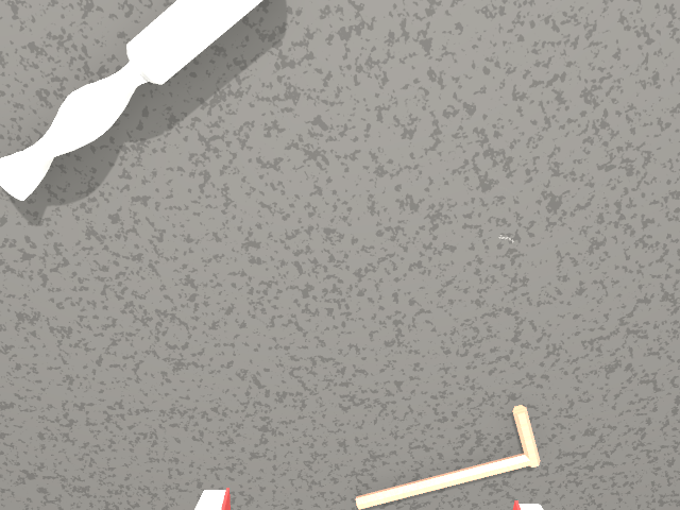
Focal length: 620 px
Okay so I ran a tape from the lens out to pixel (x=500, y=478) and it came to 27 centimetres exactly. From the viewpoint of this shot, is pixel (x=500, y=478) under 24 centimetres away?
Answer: Nope
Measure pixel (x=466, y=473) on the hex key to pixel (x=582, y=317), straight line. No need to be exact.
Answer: 8 centimetres
